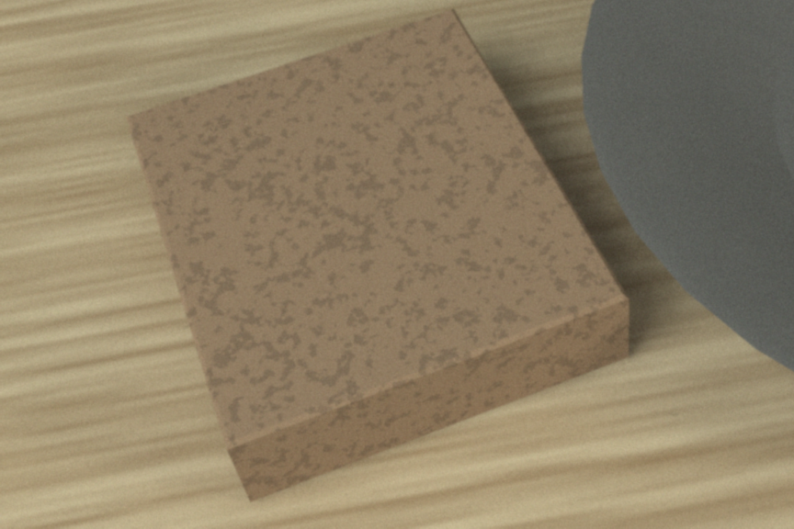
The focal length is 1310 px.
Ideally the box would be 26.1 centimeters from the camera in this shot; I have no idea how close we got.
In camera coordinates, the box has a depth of 24.9 centimeters.
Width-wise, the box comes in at 7.5 centimeters.
